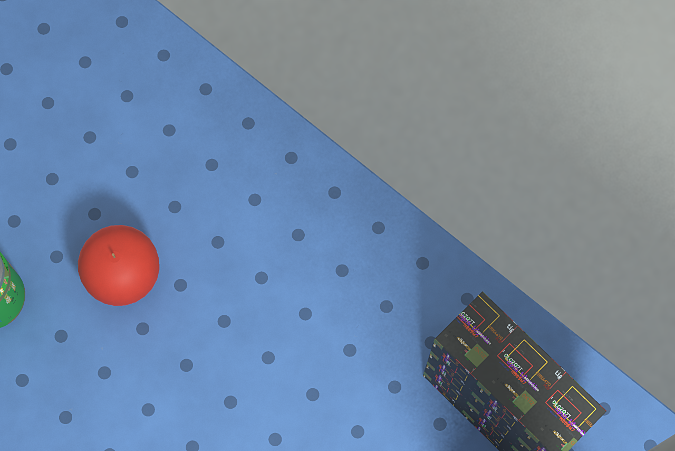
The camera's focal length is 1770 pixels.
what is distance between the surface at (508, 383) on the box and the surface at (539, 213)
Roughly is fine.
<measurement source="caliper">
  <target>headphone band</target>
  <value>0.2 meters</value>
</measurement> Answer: 1 meter
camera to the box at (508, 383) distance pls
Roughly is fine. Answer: 1.6 meters
